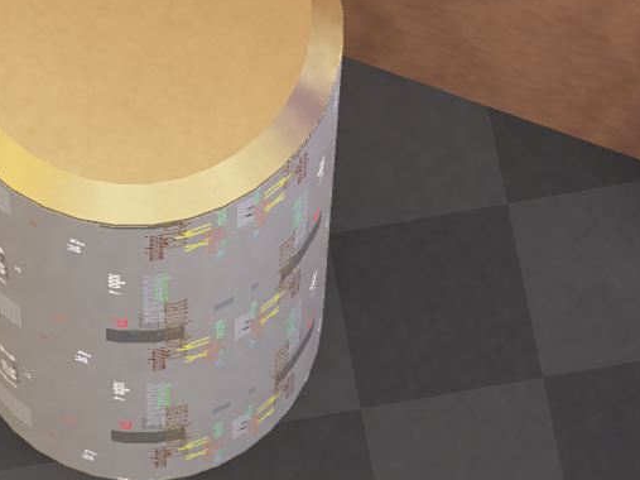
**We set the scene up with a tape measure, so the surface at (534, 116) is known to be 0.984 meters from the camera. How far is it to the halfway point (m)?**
0.492 meters

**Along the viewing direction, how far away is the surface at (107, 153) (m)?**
approx. 0.825 meters

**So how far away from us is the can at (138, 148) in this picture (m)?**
approx. 0.825 meters

